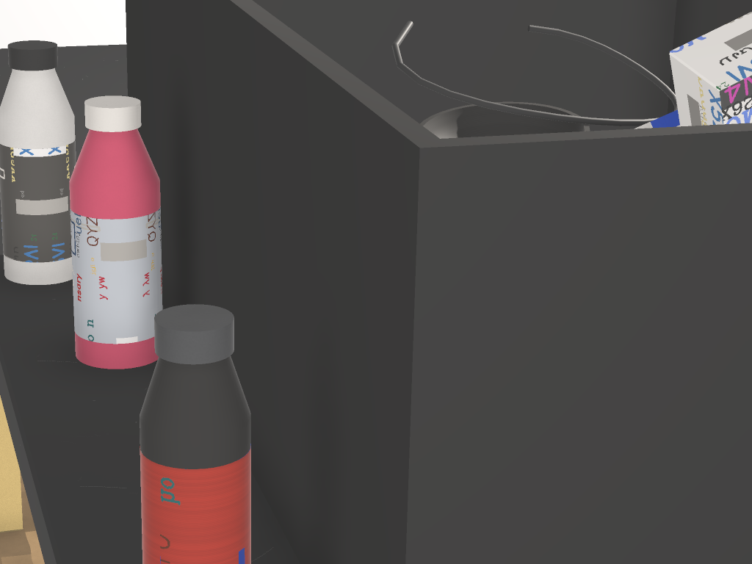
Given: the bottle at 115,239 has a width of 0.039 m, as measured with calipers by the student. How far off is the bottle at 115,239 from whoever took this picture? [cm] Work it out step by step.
True size = 3.9 cm, as given
Opposite edges: (71, 233), (160, 231)
Size in pixels = √((160 - 71)² + (233 - 231)²) = 89 px
Focal length ≈ 1670 px
Distance = focal length × true size / size in pixels = 1670 × 3.9 / 89 = 73.2 cm
